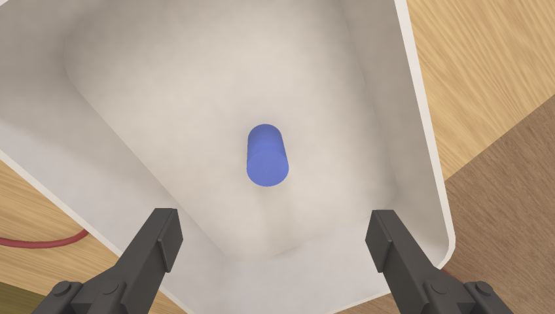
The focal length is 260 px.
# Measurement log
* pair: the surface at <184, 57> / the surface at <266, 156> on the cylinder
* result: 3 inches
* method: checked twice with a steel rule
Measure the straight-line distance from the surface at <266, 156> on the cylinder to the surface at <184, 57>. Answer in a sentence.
I get 3 inches.
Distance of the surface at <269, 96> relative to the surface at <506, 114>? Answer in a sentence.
I get 7 inches.
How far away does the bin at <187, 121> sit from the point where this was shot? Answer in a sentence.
It's 7 inches away.
